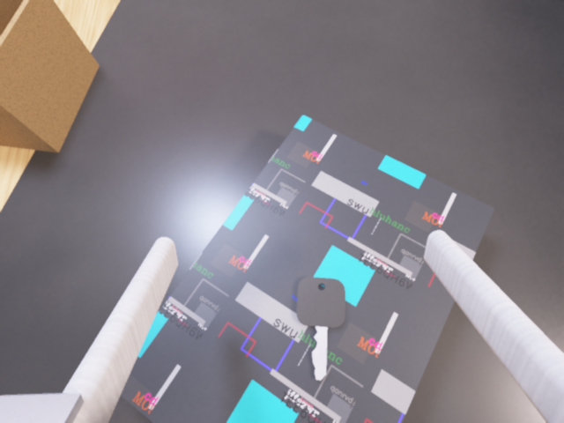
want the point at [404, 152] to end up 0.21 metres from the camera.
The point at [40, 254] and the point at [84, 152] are 0.088 metres apart.
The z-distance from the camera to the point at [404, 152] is 0.265 metres.
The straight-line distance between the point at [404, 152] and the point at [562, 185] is 0.118 metres.
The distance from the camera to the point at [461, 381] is 0.203 metres.
